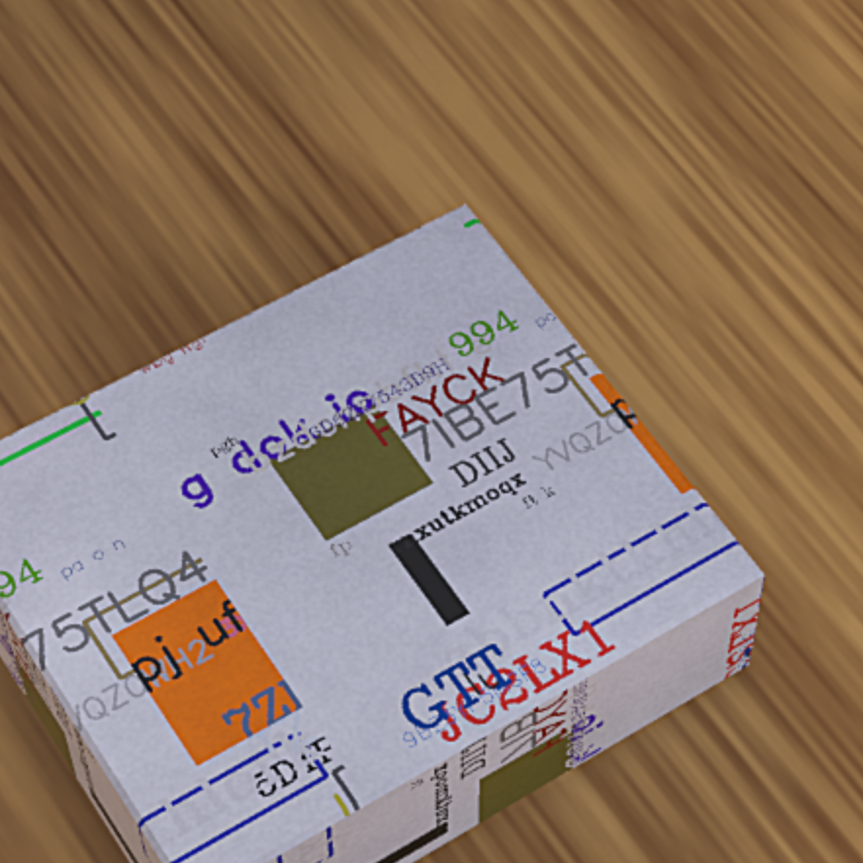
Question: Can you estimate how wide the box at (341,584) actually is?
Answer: 88 mm

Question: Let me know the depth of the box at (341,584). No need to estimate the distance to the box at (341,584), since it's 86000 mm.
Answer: About 364 mm, going by the photo. Is 86000 mm a typo?

